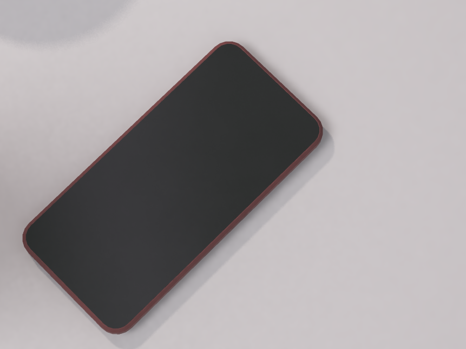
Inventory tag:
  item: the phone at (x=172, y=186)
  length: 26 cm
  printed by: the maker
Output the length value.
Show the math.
Real size = 26.0 cm, as given
So the length is 26.0 cm.
